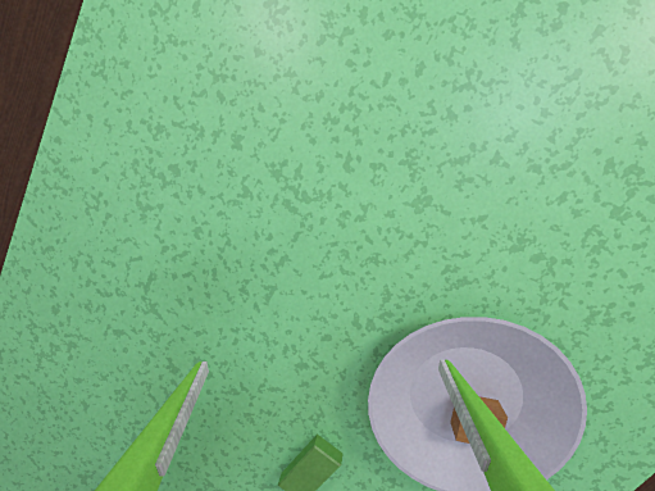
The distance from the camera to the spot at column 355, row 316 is 10 in.
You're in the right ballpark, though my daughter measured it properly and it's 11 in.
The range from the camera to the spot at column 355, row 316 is 11 in.
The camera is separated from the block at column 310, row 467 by 11.8 in.
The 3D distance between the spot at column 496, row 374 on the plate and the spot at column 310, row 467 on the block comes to 7.6 in.
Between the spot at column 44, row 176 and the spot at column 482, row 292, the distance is 16.3 in.
